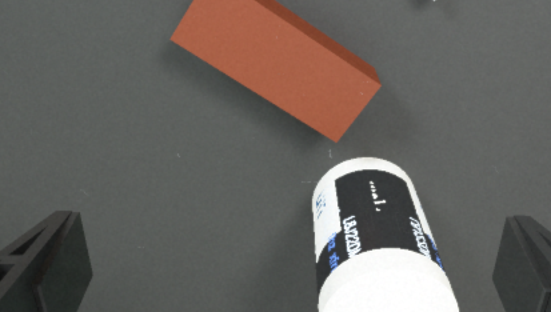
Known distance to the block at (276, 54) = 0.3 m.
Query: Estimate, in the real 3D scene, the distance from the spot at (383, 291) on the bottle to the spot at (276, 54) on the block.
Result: 0.128 m
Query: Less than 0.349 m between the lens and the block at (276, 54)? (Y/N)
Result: Y
